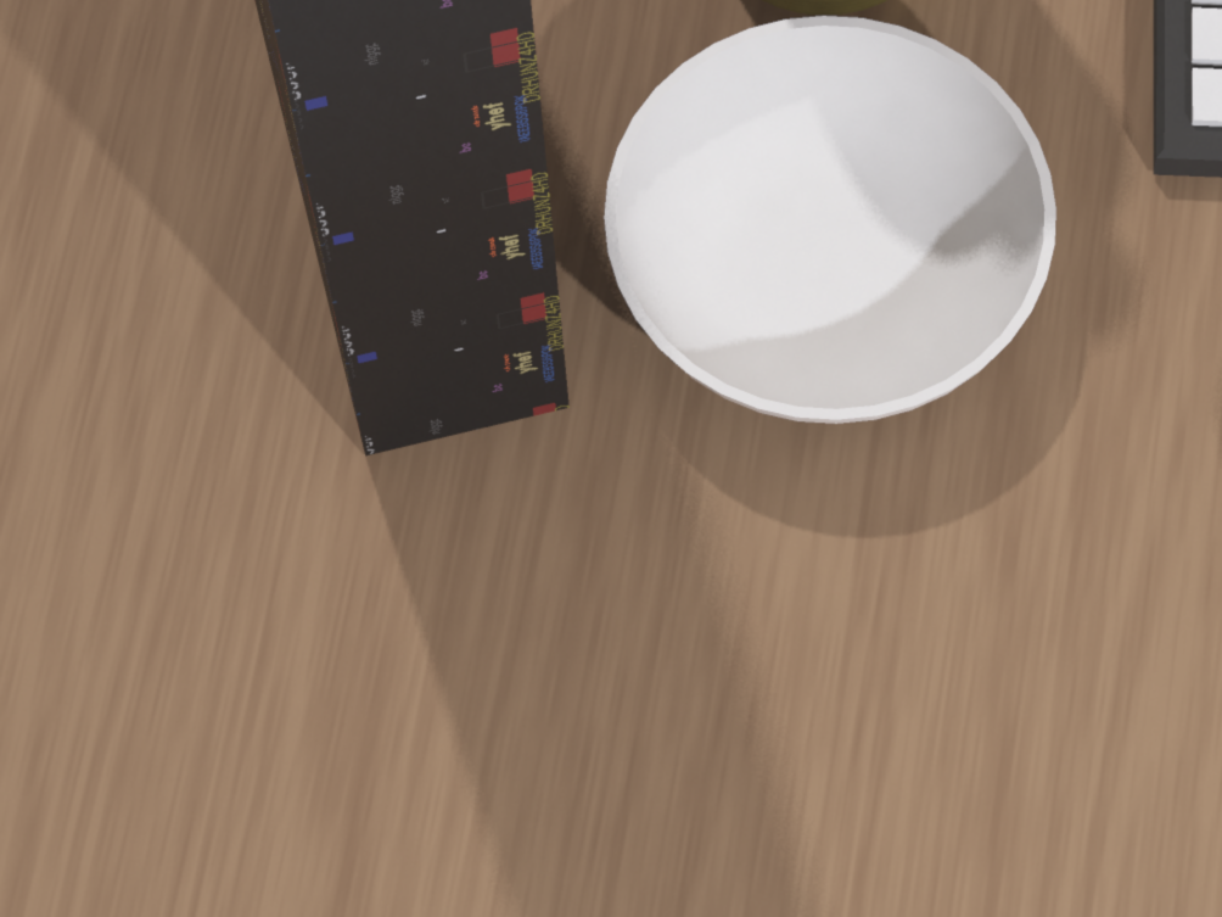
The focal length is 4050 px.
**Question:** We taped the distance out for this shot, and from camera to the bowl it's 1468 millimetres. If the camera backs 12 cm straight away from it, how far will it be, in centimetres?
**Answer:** 158.8 cm

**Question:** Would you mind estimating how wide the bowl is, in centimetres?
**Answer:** ~15.7 cm

